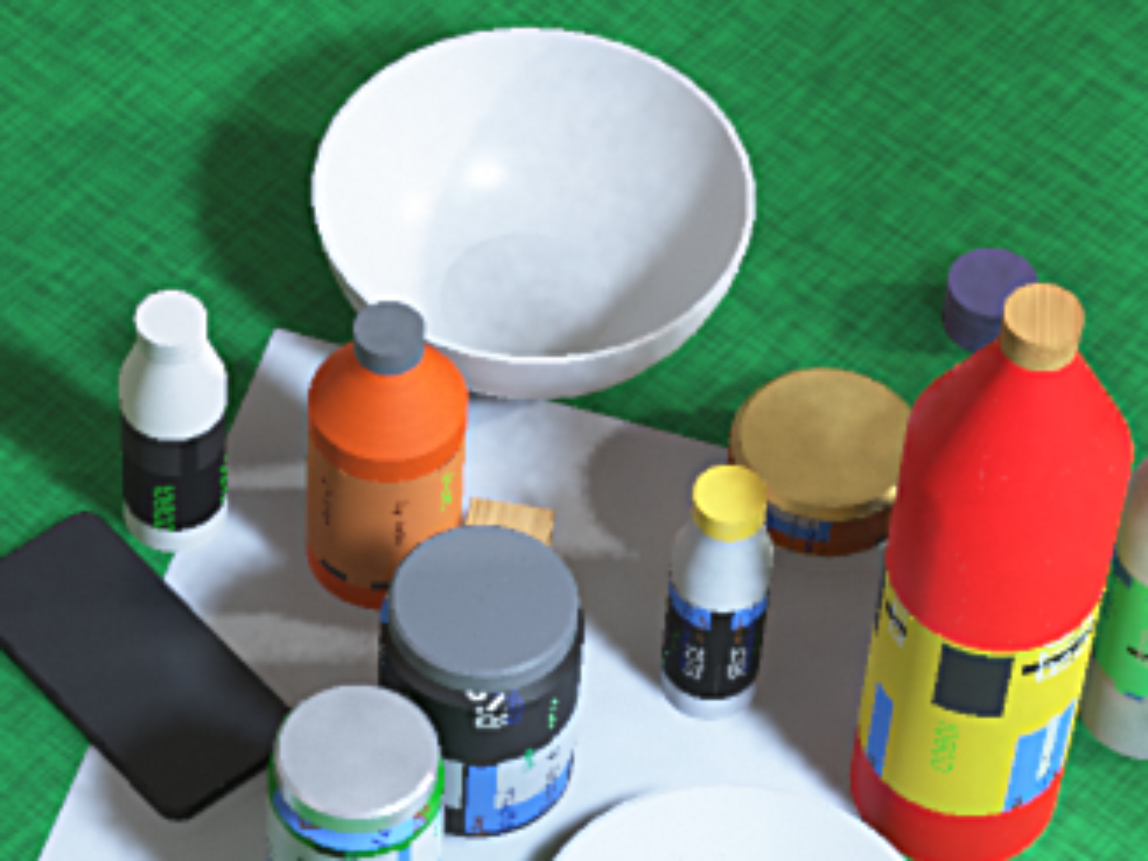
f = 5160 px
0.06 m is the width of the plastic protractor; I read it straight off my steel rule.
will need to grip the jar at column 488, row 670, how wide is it I'd estimate 0.08 m.
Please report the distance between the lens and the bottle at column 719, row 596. Somewhere near 2.15 m.
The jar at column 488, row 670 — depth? Somewhere near 2.09 m.
